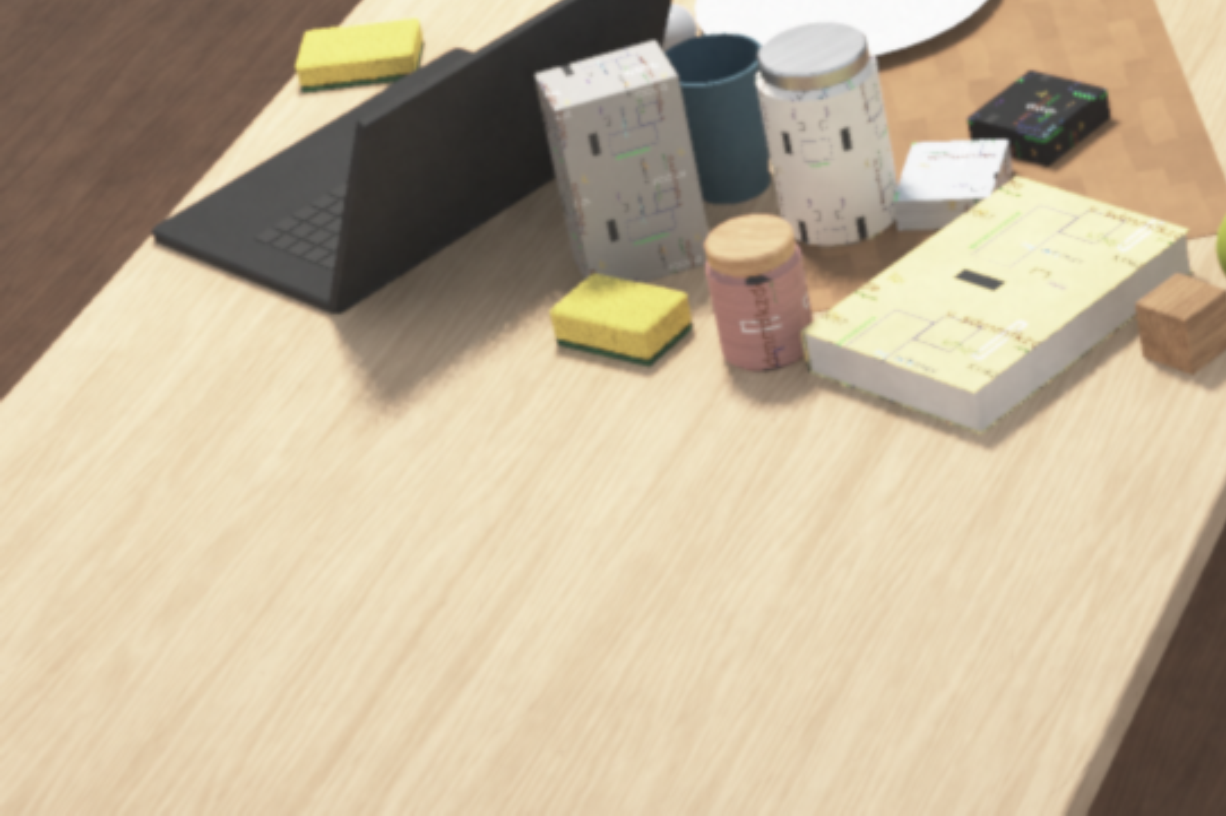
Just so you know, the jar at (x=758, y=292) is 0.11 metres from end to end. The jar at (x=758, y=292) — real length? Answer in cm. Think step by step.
Physical size ≈ 11.0 cm (given)
There's nothing to calculate: the length is 11.0 cm.
